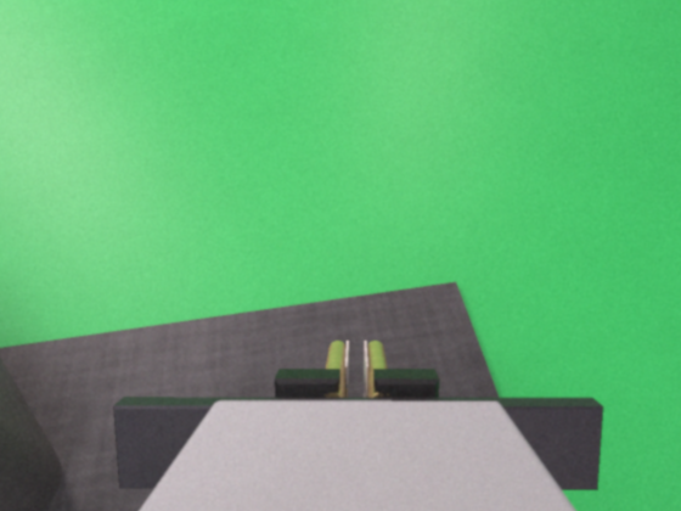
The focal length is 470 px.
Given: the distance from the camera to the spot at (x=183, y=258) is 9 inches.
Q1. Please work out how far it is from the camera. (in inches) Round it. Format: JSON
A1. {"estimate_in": 9}

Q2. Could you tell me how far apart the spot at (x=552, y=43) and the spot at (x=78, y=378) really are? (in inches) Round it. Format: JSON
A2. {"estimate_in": 15}

